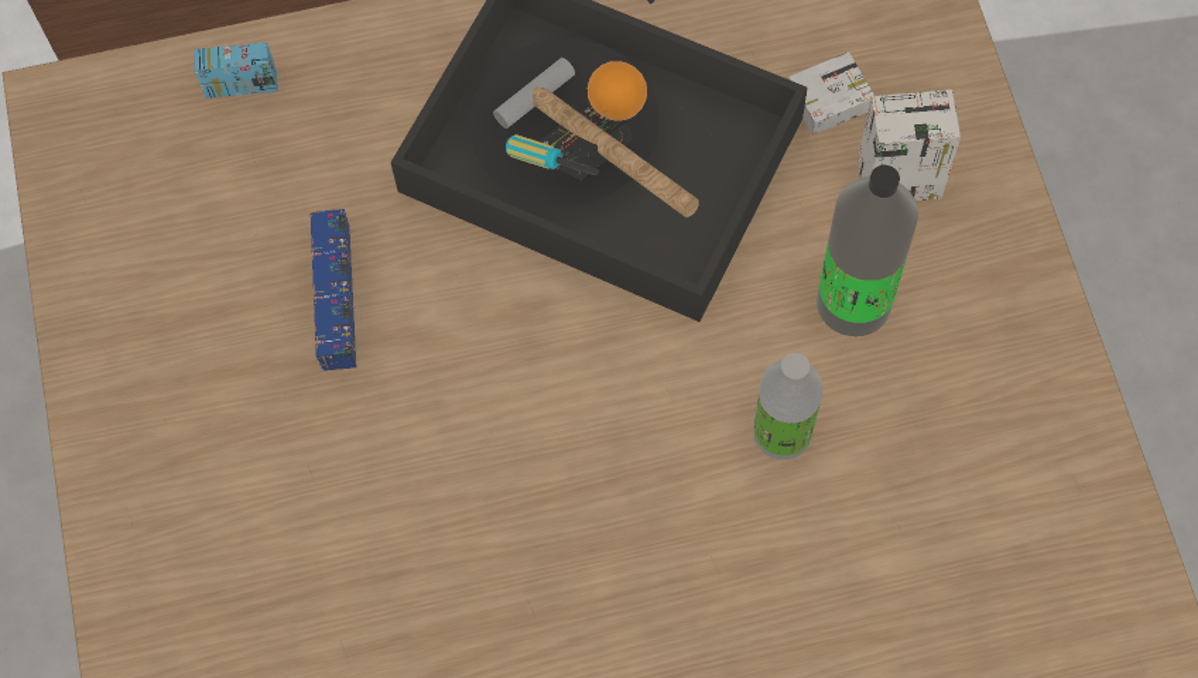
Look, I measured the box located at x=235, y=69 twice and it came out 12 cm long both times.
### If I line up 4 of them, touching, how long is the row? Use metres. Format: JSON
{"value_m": 0.48}

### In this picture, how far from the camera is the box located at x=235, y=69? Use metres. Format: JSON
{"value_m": 3.03}

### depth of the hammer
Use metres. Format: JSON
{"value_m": 2.96}

